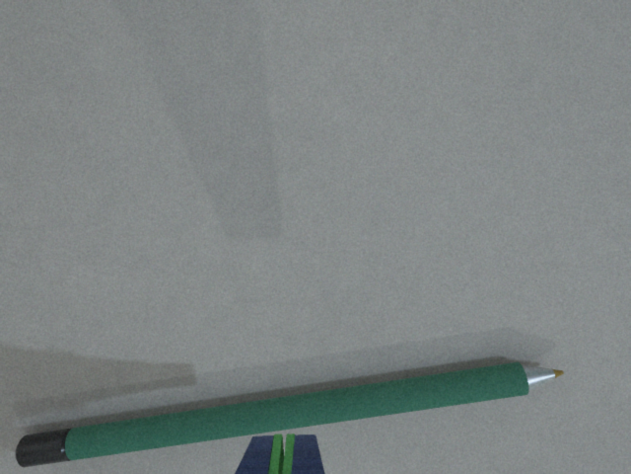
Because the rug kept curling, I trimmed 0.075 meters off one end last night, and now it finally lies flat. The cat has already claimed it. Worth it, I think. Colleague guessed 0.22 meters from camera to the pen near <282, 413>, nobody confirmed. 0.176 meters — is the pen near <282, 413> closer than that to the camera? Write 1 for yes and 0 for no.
1
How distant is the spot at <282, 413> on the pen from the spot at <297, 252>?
approx. 0.04 meters
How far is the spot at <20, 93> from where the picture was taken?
approx. 0.098 meters
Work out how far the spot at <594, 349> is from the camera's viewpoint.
approx. 0.115 meters
